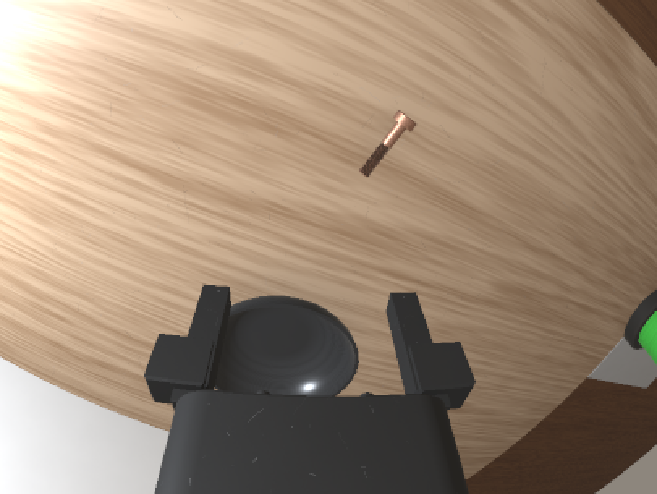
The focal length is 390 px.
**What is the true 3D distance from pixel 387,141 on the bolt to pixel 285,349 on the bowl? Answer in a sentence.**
In the real scene, pixel 387,141 on the bolt and pixel 285,349 on the bowl are separated by 202 mm, point to point.

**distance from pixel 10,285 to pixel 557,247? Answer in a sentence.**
Measured point to point, pixel 10,285 and pixel 557,247 are 528 mm apart.

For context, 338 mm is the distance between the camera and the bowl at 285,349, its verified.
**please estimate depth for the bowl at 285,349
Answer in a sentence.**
In camera coordinates, the bowl at 285,349 has a depth of 338 mm.

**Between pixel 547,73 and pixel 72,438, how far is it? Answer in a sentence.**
Measured point to point, pixel 72,438 and pixel 547,73 are 671 mm apart.

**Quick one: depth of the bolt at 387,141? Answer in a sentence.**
The distance from the camera to the bolt at 387,141 is 240 mm.

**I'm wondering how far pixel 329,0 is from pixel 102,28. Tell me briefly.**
Straight-line distance, pixel 102,28 to pixel 329,0: 151 mm.

